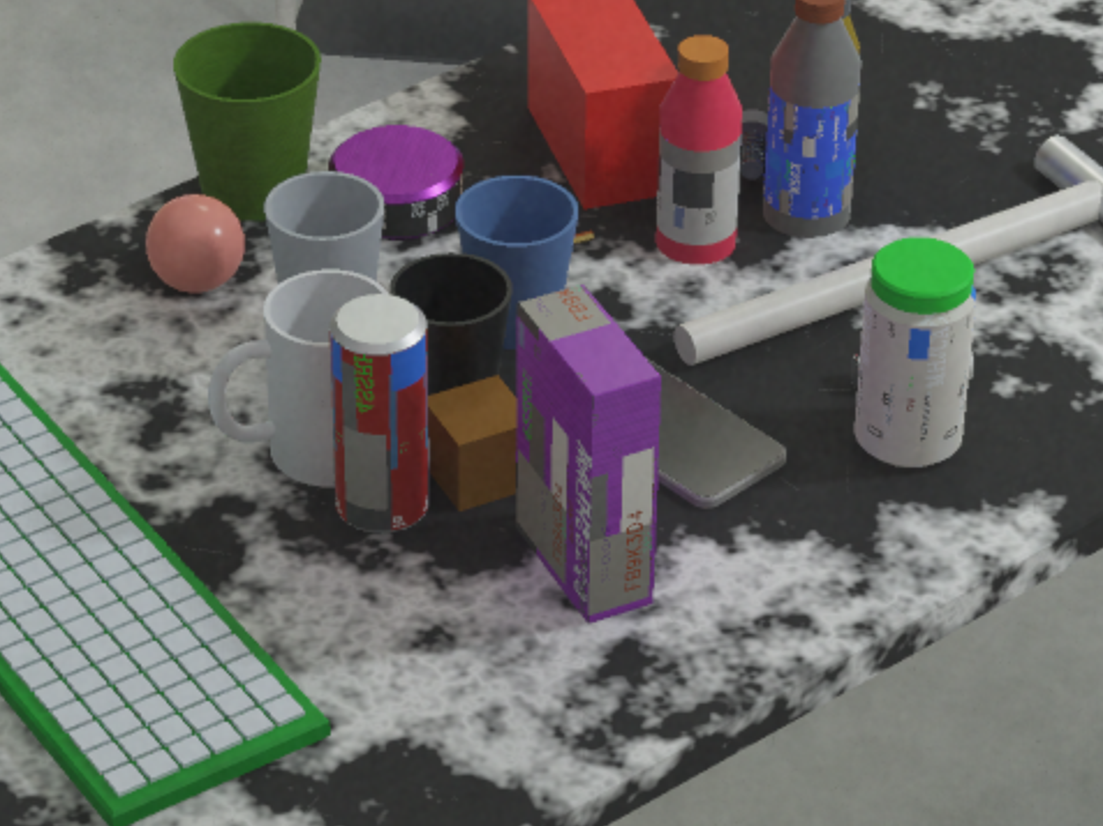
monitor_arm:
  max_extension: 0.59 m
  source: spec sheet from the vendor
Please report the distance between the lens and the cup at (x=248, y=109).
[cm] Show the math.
Real span ≈ 12.5 cm
Edges: (247, 24), (247, 220)
Span in pixels = 220 − 24 = 196 px
Focal length ≈ 3700 px
Depth = focal length × real span ÷ span in pixels = 3700 × 12.5 ÷ 196 = 236.0 cm
